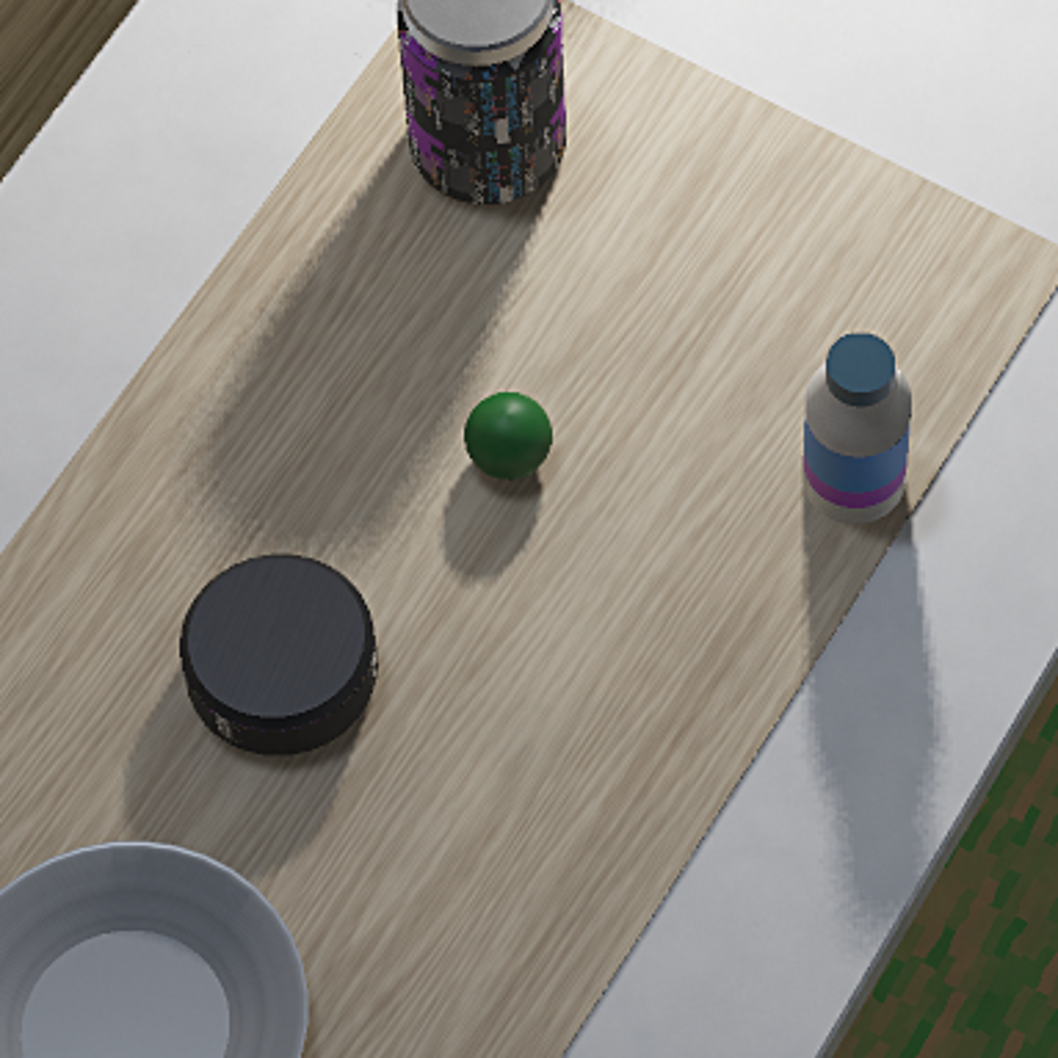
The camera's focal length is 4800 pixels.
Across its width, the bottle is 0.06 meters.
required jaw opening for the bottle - 0.06 meters
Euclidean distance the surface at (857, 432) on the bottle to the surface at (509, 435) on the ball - 0.22 meters
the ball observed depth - 2.88 meters
